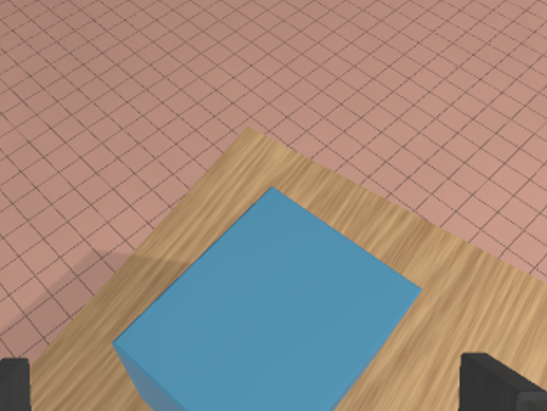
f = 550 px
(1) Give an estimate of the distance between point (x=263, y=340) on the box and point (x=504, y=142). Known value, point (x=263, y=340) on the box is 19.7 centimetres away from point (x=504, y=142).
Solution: 19.7 centimetres
